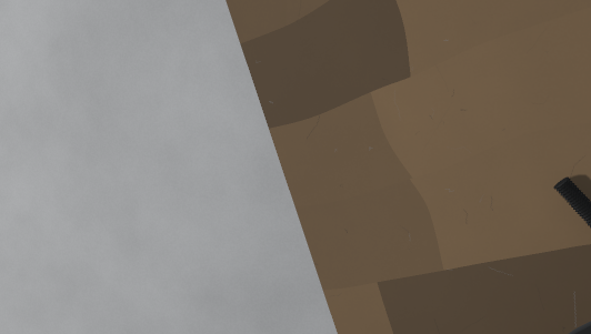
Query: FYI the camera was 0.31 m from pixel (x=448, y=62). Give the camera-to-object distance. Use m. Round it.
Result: 0.31
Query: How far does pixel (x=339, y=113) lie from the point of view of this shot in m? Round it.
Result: 0.33
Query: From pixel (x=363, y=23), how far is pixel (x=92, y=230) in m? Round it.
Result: 0.21
